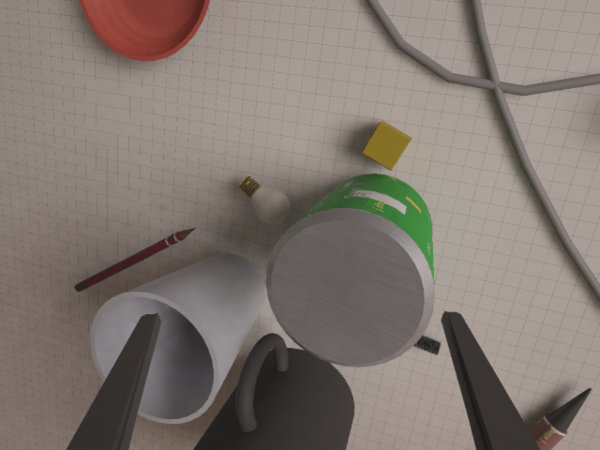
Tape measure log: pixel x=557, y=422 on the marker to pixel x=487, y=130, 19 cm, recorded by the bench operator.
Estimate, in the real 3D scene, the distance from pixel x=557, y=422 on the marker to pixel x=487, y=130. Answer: 19 cm
